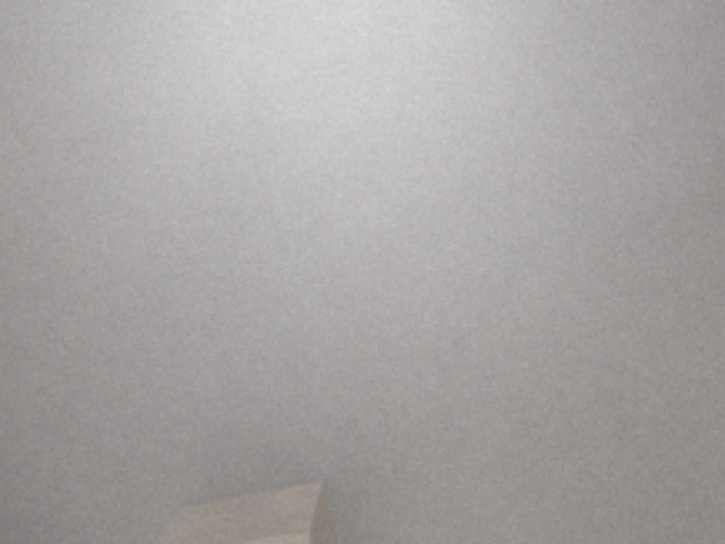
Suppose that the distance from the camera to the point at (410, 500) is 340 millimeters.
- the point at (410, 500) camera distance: 340 millimeters
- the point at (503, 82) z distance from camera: 332 millimeters
